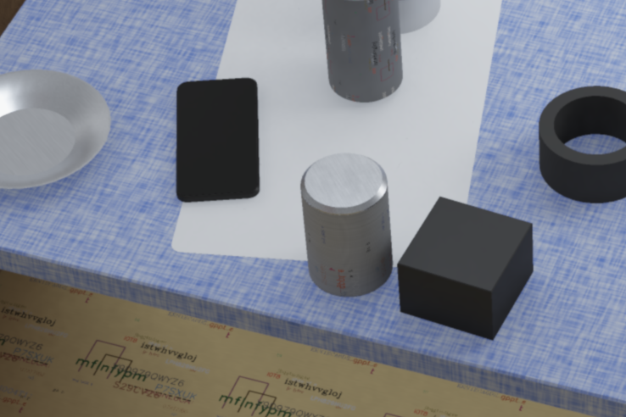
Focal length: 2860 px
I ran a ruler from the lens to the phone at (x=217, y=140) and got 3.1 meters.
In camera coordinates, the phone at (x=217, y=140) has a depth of 3.1 meters.
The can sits 2.9 meters from the camera.
